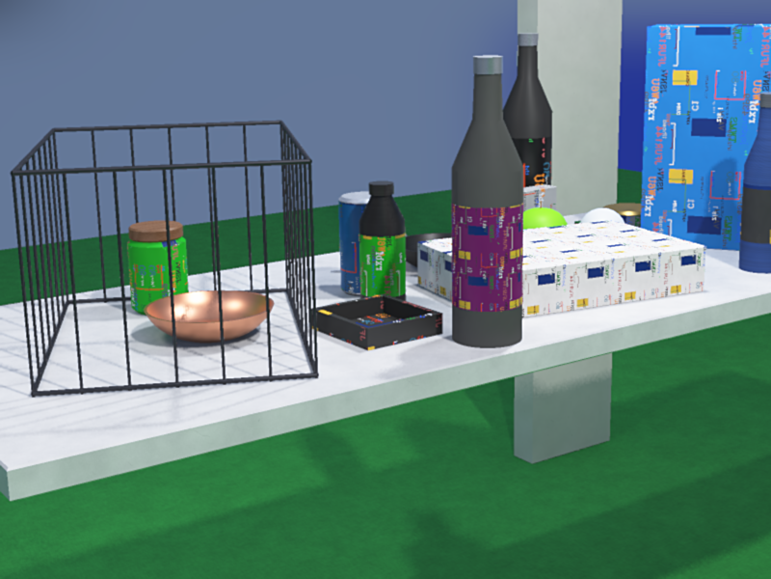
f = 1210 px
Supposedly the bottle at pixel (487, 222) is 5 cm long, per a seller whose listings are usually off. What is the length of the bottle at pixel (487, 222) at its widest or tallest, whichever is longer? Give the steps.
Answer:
Depth ≈ 125.8 cm
Opposite edges: (487, 56), (487, 347)
Apparent size = 347 - 56 = 291 px
Real size = depth × apparent size / focal length = 125.8 × 291 / 1210 = 30.3 cm
